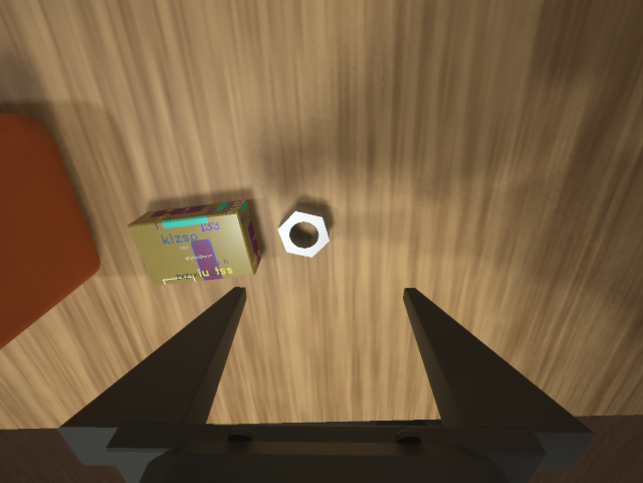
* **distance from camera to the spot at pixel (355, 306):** 8.1 inches
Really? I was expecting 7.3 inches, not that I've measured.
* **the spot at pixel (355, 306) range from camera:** 8.1 inches
